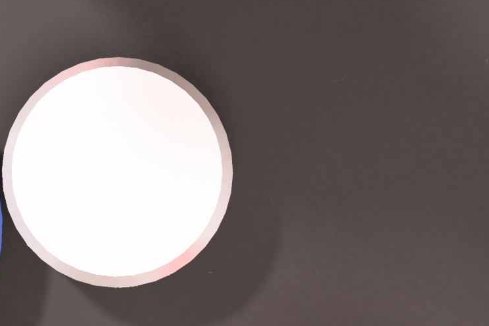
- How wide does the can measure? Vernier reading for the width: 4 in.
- 4 in
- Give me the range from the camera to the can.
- approx. 25.4 in
